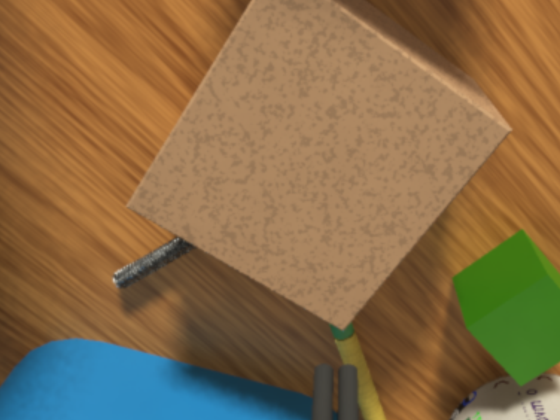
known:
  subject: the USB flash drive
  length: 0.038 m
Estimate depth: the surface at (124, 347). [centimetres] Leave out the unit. 28.8
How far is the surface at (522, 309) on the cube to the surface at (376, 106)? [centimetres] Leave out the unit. 10.3
